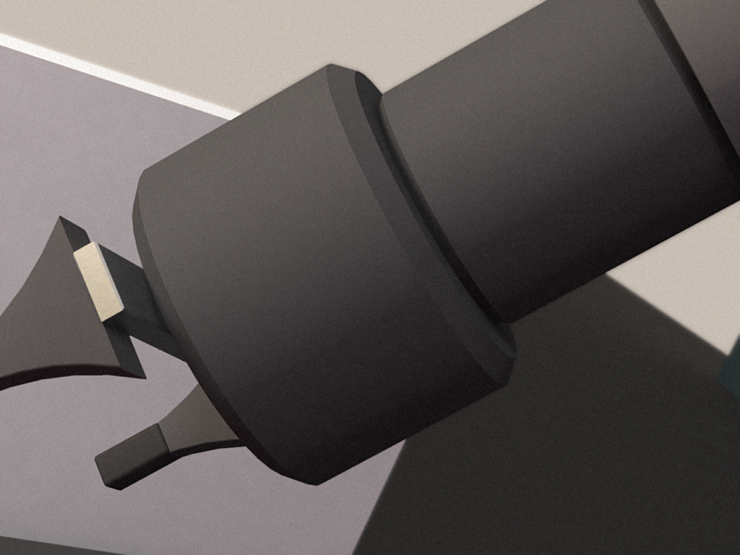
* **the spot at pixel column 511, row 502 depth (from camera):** 330 cm
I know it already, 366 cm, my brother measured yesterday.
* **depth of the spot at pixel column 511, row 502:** 366 cm
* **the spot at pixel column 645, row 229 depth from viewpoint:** 45 cm
